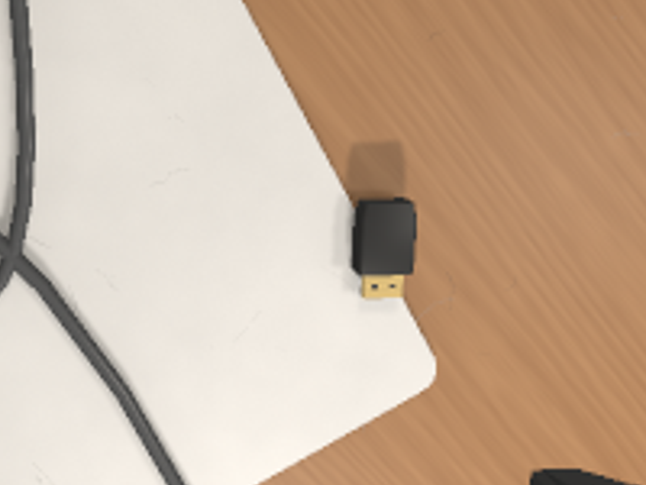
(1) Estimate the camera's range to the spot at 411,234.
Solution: The depth of the spot at 411,234 is 30.6 cm.
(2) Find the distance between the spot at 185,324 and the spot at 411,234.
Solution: From the spot at 185,324 to the spot at 411,234 it is 8.4 cm.
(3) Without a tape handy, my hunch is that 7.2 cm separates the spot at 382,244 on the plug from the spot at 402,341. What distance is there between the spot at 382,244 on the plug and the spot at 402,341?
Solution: Between the spot at 382,244 on the plug and the spot at 402,341, the distance is 4.3 cm.
